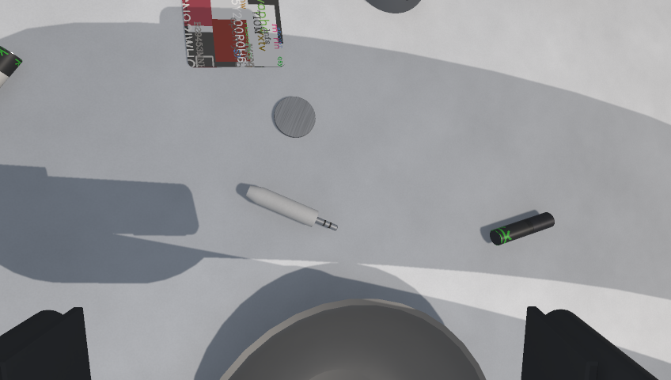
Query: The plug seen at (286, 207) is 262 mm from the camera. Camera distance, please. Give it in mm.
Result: It's 262 mm.
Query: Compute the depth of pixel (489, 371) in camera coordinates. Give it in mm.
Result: That's 303 mm.
